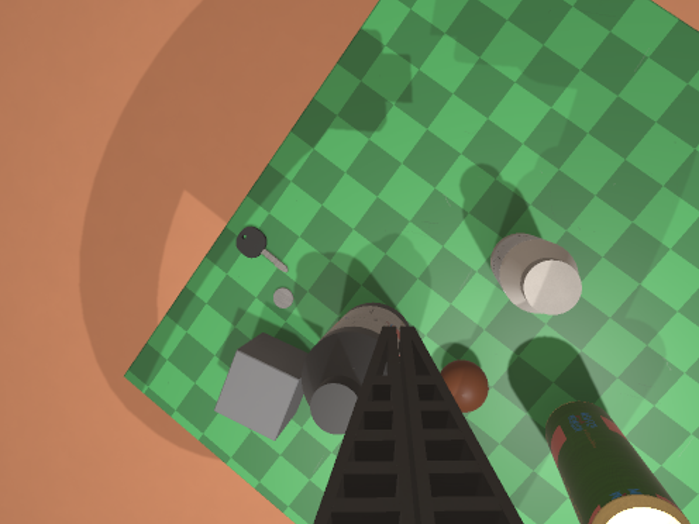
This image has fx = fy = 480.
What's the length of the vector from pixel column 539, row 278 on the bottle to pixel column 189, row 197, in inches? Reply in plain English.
Estimated: 41.5 inches.
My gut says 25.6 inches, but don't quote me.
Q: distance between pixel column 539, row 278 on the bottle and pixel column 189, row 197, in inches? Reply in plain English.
I'd say 41.5 inches.
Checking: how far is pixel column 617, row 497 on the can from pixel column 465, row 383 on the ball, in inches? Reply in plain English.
They're about 4.8 inches apart.
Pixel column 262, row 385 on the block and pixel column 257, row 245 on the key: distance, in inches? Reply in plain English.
4.6 inches or so.
